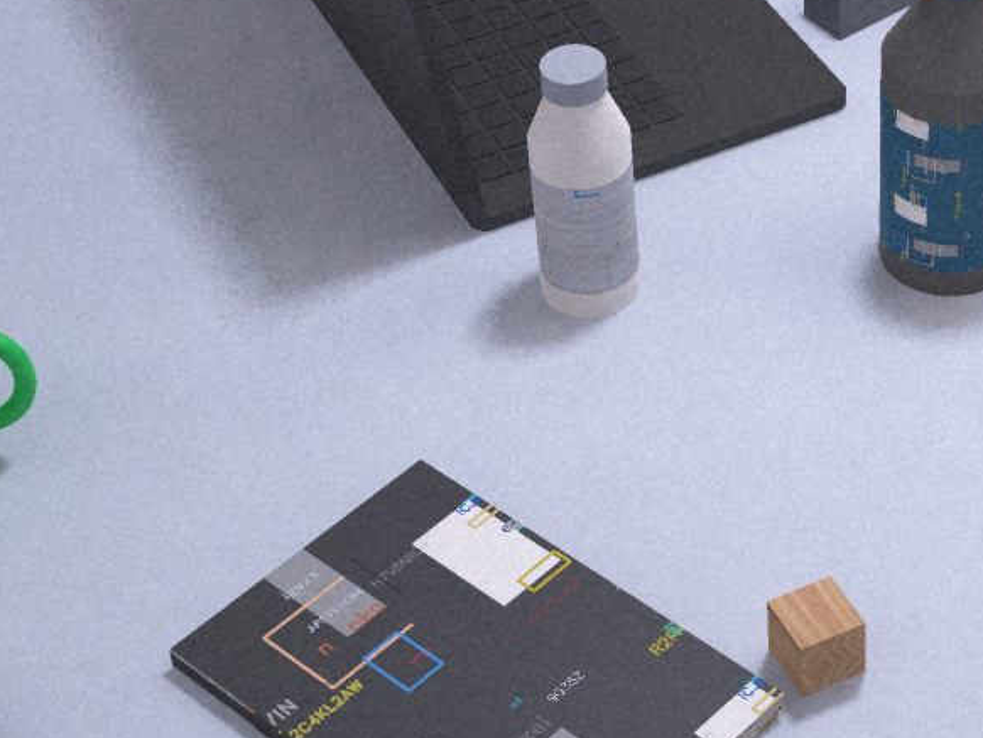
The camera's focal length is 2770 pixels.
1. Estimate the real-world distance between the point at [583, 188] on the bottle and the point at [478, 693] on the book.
about 25.3 centimetres
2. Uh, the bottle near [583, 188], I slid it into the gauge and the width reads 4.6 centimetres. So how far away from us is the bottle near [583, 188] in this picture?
about 127.3 centimetres
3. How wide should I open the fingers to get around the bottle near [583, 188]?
4.6 centimetres
